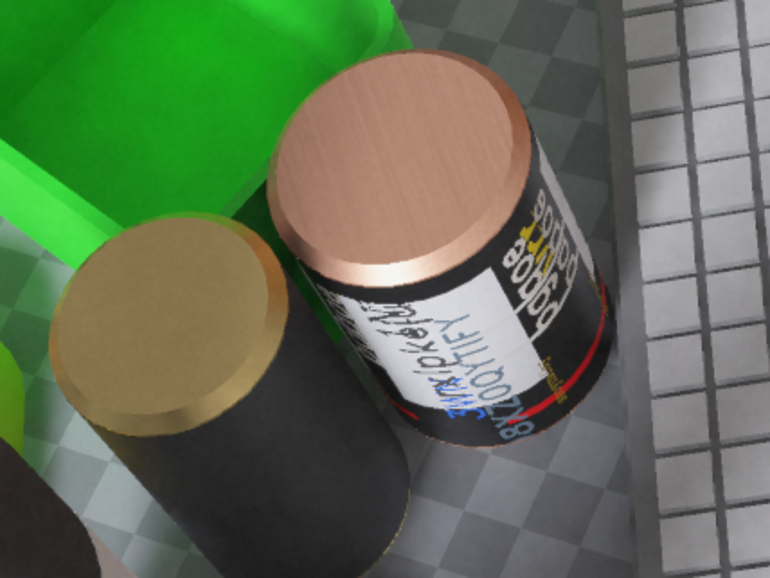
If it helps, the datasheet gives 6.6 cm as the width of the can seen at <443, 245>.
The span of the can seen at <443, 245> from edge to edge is 6.6 cm.
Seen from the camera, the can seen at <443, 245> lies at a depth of 70 cm.
